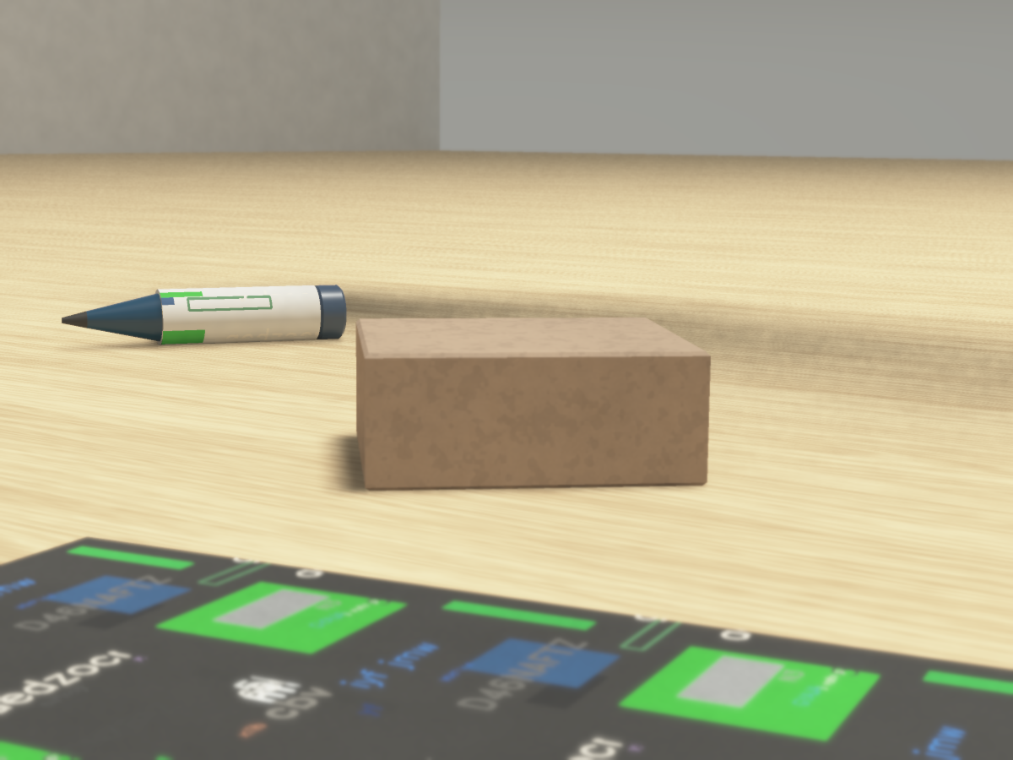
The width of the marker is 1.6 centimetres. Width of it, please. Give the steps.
Real span = 1.6 cm, as given
No estimate is needed, so the answer is 1.6 cm.
